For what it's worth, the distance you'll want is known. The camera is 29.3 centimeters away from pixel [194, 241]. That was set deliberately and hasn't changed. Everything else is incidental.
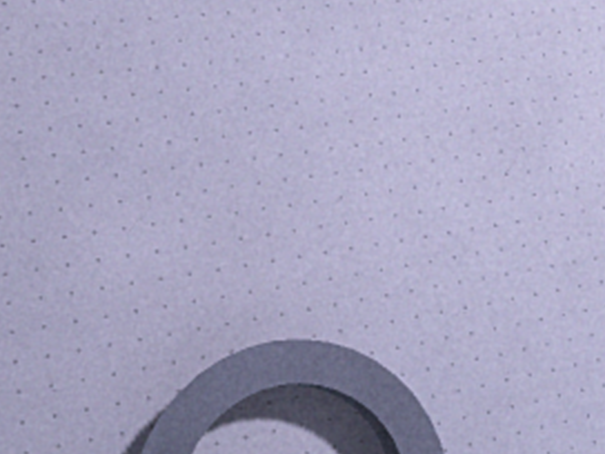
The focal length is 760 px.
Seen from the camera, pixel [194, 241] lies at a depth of 29.3 centimeters.
